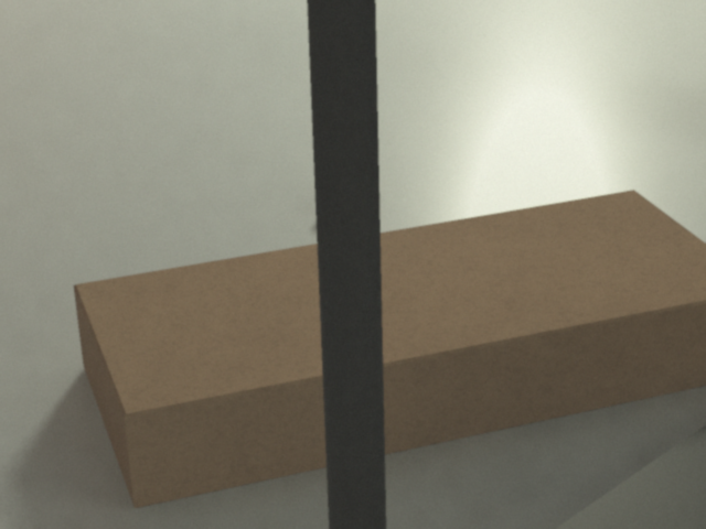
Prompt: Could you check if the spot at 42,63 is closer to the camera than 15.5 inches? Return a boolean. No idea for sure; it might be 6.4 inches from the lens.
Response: false

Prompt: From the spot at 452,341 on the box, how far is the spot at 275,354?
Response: about 2.1 inches

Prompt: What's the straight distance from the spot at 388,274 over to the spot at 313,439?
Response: about 2.9 inches

